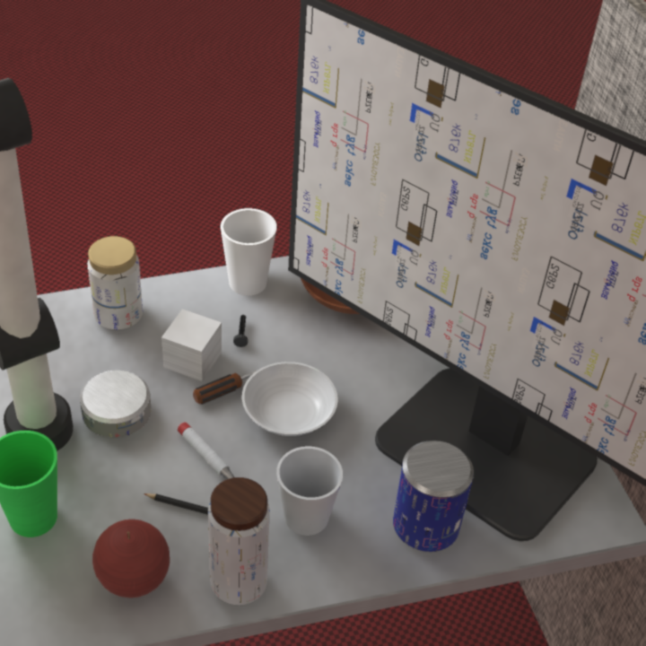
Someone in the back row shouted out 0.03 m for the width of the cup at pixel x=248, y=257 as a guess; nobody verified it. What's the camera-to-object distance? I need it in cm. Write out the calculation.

True span ≈ 6.1 cm
Endpoints: (224, 252), (271, 252)
Span in pixels = 271 - 224 = 47 px
Focal length ≈ 1110 px
Distance from the camera = focal length * true span / span in pixels = 1110 * 6.1 / 47 = 144.1 cm
